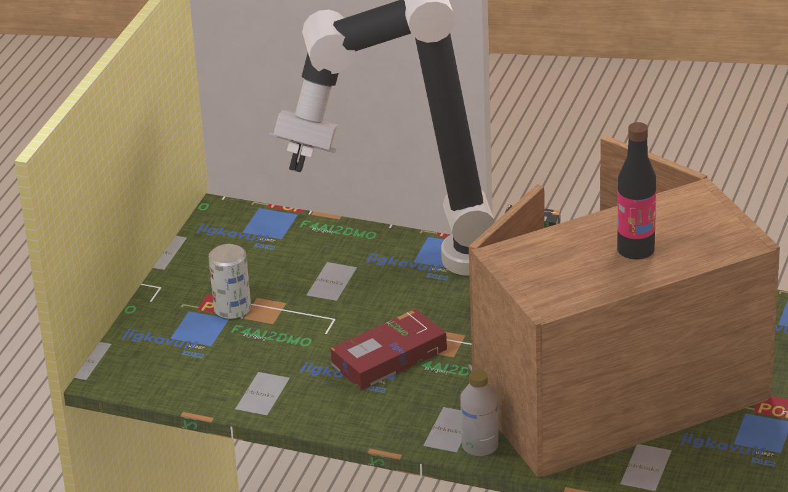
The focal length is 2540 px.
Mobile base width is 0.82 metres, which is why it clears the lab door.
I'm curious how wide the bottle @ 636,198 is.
0.06 metres
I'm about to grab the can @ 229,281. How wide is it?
0.06 metres
